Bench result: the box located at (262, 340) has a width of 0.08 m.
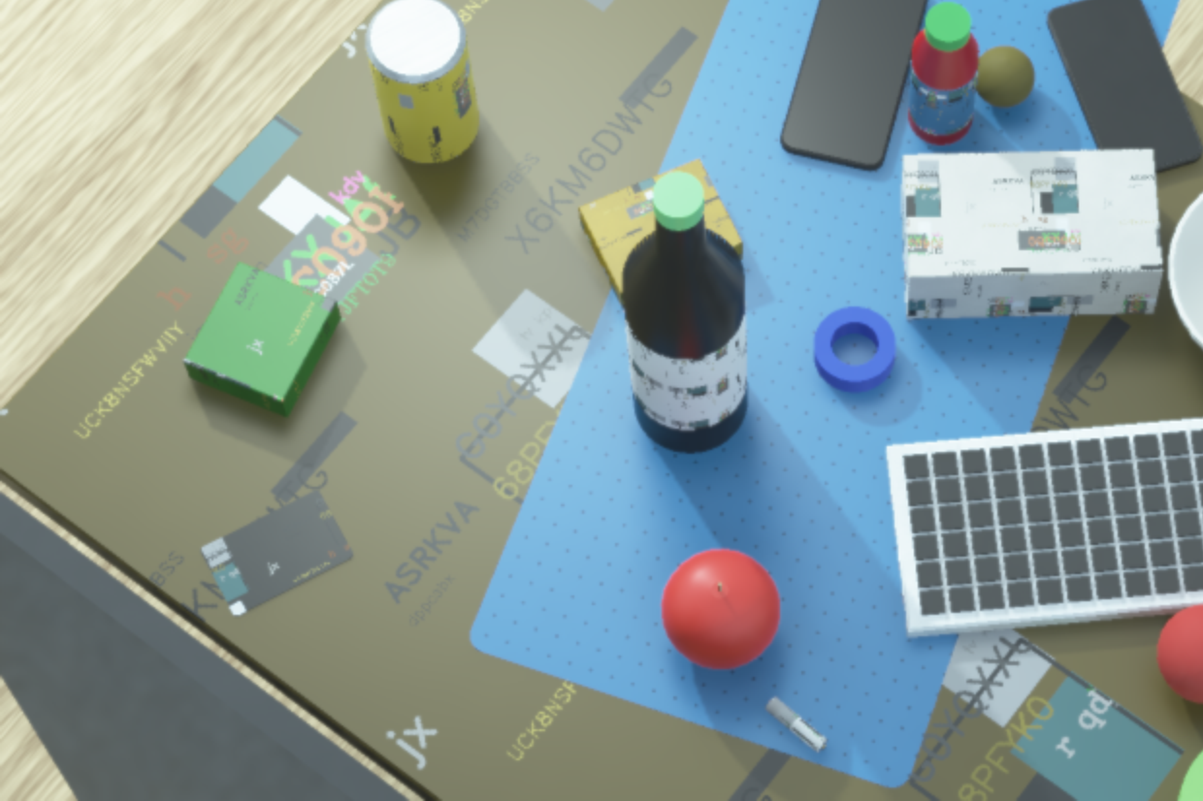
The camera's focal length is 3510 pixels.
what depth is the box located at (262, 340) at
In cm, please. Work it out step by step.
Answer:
Real size ≈ 8.0 cm (from the question)
Edge pixels: (211, 312), (312, 366)
Size in the image = √((312 - 211)² + (366 - 312)²) = 115 px
Distance = focal length · real size / size in the image = 3510 · 8.0 / 115 = 244.2 cm
